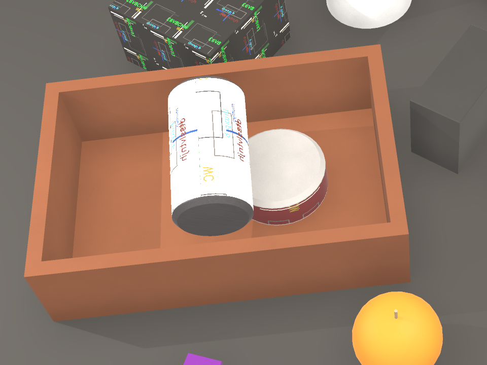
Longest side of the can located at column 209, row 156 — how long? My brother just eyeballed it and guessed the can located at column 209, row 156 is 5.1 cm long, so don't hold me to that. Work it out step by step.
Depth ≈ 82.6 cm
Endpoints: (207, 76), (213, 236)
Apparent size = √((213 − 207)² + (236 − 76)²) = 160 px
Focal length ≈ 990 px
Physical size = depth × apparent size ÷ focal length = 82.6 × 160 ÷ 990 = 13.3 cm
